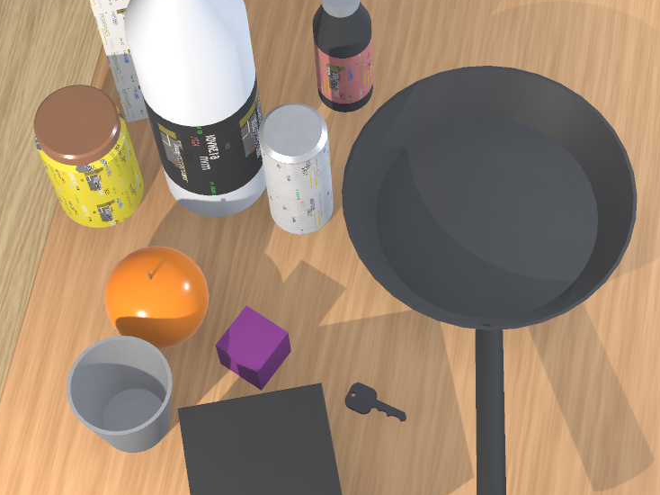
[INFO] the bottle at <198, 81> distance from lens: 1164 mm.
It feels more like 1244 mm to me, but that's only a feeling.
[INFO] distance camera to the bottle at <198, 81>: 1164 mm.
